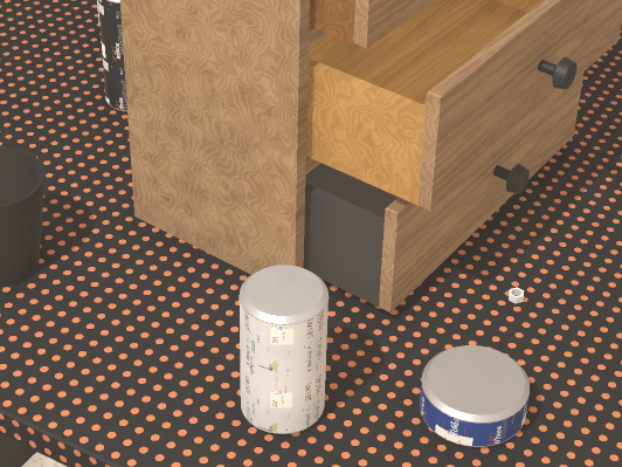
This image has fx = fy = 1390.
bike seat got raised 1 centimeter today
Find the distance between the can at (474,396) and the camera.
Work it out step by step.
True size ≈ 8.2 cm
Endpoints: (421, 388), (526, 404)
Size in pixels = sqrt((526 - 421)^2 + (404 - 388)^2) = 106 px
Depth = focal length * true size / size in pixels = 1390 * 8.2 / 106 = 107.5 cm
